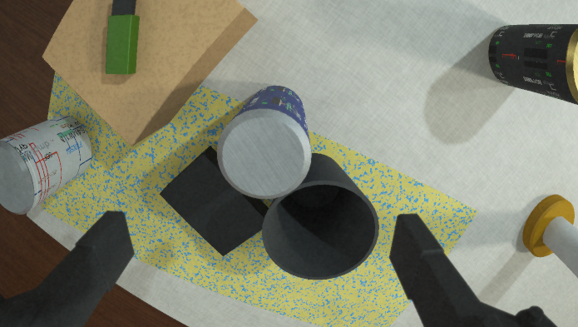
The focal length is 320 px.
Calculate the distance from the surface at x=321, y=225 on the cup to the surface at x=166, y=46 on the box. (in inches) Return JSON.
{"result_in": 8.2}

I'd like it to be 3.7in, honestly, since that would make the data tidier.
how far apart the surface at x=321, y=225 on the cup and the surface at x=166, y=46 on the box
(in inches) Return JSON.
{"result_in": 8.2}

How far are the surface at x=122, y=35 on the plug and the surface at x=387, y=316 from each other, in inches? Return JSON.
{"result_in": 17.3}

